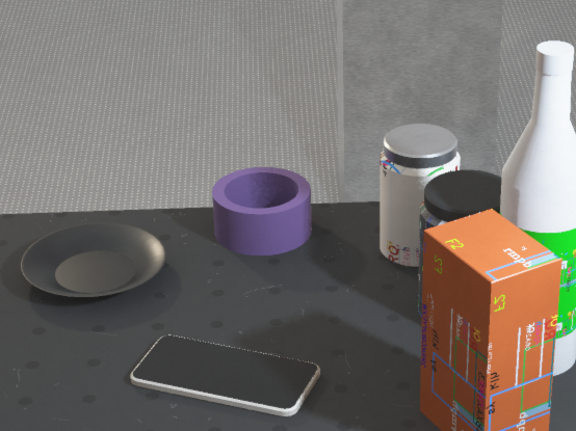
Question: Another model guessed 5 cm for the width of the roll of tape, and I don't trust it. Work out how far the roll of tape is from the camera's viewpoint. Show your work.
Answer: Physical size ≈ 9.7 cm
Edges: (214, 213), (310, 209)
Apparent size = √((310 - 214)² + (213 - 209)²) = 96 px
Focal length ≈ 1570 px
Distance from the camera = focal length · physical size / apparent size = 1570 · 9.7 / 96 = 158.6 cm
